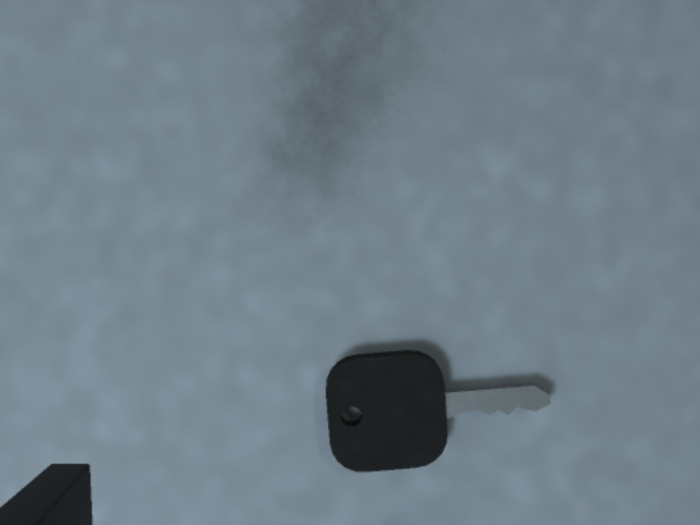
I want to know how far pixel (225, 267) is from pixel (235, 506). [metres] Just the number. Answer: 0.048
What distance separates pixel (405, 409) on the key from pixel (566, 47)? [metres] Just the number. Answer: 0.074
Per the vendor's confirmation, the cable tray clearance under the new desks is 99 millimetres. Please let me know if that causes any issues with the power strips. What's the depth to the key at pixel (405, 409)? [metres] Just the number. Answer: 0.166
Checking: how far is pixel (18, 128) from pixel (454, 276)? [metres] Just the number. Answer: 0.085
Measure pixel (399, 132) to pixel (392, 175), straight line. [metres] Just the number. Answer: 0.008
